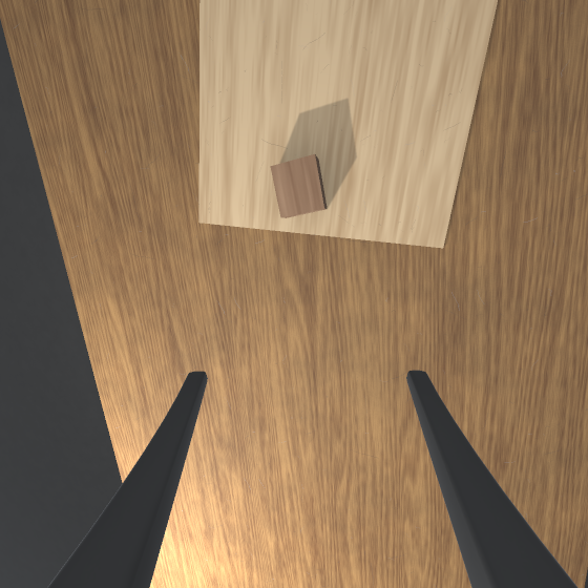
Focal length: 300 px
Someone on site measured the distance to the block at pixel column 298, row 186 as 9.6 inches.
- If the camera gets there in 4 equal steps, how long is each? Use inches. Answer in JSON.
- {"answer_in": 2.4}
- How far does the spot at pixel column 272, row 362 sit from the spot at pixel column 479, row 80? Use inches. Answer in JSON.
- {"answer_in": 11.7}
